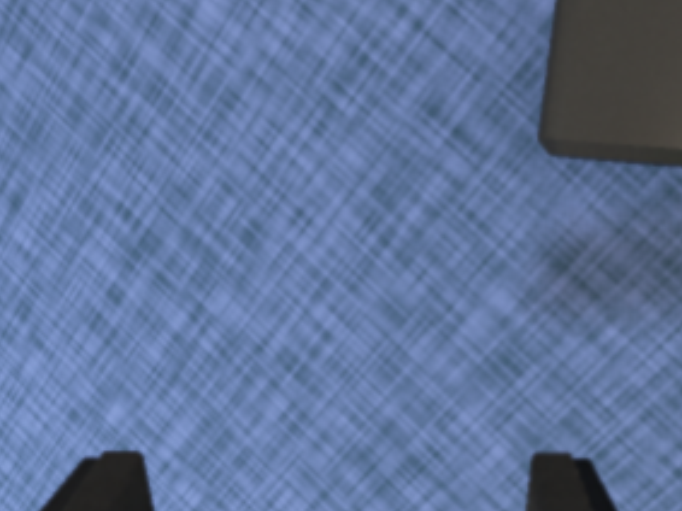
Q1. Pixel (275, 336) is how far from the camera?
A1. Roughly 0.184 m from the viewpoint.

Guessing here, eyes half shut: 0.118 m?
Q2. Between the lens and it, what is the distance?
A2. 0.184 m, roughly.

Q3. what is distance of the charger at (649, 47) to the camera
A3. 0.129 m from the camera.

